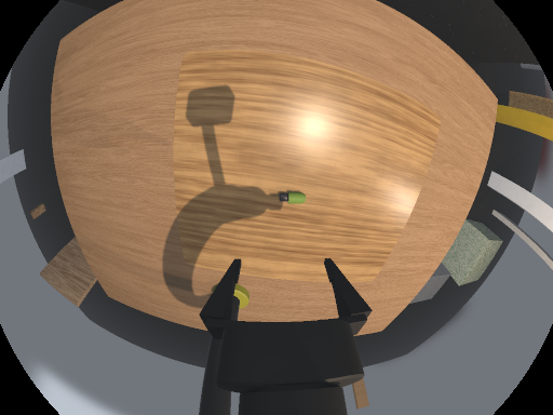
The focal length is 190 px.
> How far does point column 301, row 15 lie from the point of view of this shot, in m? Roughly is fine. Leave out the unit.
0.16
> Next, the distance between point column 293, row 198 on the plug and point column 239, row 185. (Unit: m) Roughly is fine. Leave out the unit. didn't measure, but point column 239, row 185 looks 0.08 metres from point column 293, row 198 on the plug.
0.09
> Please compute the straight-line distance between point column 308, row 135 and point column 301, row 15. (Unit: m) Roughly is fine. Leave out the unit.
0.19
